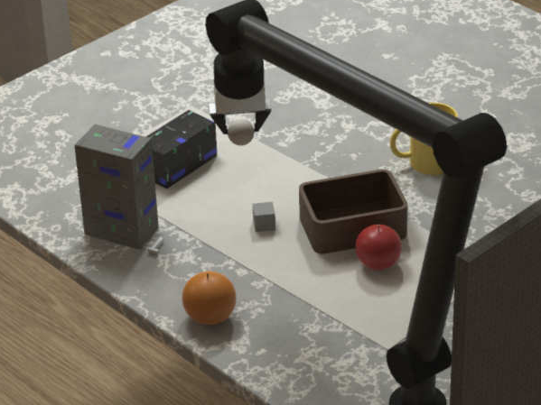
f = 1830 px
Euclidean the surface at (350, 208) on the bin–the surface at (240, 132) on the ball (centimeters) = 36
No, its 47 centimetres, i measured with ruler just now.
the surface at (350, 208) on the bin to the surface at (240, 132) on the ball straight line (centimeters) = 47
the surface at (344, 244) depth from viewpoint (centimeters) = 380
